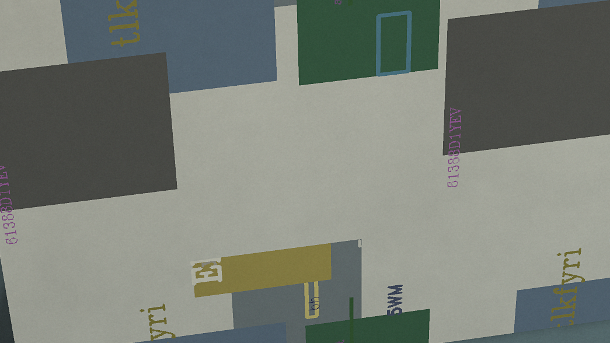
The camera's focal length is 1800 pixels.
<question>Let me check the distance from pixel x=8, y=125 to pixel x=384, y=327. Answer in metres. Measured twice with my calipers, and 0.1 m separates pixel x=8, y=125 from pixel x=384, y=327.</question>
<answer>0.1 m</answer>
